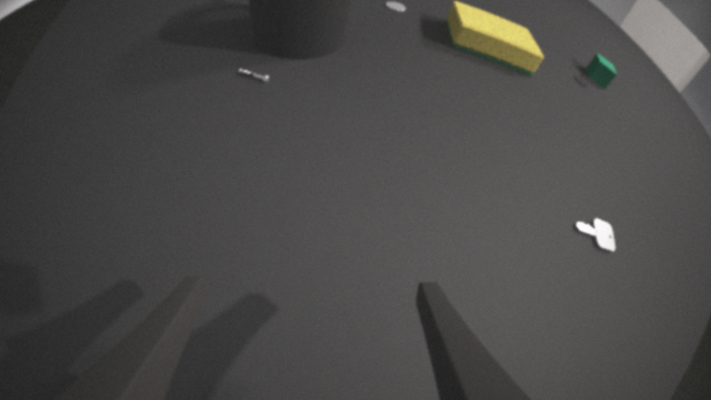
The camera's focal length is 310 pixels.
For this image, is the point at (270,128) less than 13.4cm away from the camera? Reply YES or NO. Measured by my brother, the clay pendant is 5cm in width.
NO
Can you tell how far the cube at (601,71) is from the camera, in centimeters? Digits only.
33.6
